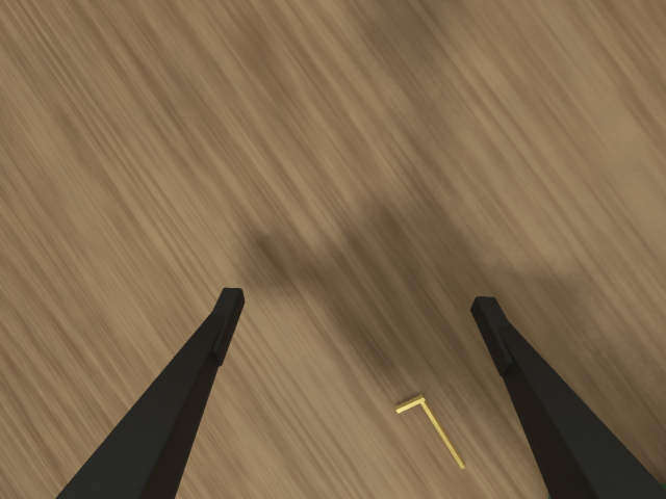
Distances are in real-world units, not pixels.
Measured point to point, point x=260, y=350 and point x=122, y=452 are 11.2cm apart.
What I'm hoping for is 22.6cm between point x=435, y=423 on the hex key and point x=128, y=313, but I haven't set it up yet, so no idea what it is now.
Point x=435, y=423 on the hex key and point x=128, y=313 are 20.6cm apart.
